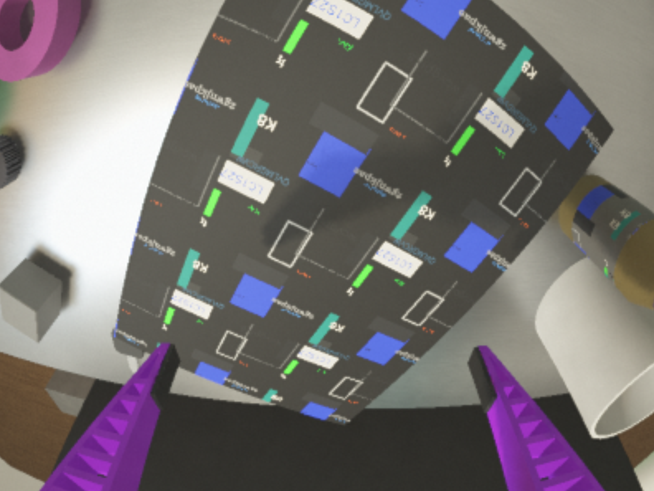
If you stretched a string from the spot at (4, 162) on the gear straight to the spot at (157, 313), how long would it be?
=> 136 millimeters
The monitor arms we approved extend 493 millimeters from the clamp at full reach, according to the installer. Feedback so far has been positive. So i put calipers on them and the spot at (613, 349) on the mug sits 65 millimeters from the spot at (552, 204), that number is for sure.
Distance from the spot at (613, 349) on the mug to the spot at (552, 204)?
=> 65 millimeters
